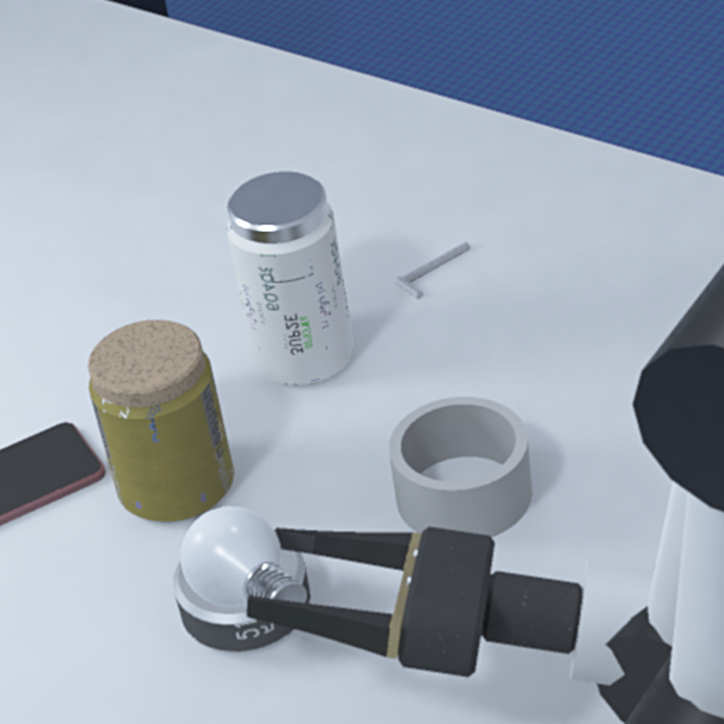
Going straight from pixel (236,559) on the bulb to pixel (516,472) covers 9.8 inches.
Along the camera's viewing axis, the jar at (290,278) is 54.4 inches out.
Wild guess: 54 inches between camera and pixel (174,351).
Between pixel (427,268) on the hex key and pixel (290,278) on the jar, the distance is 7.2 inches.
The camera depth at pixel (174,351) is 51.4 inches.
